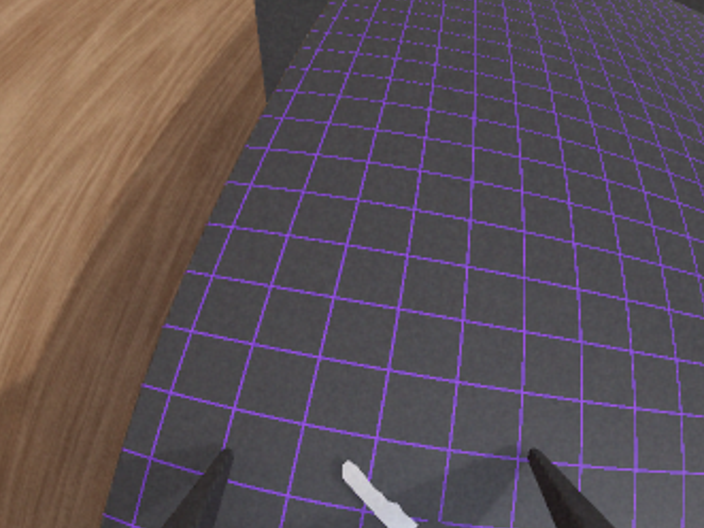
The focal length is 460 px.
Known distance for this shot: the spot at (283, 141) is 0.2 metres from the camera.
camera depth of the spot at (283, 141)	0.2 metres.
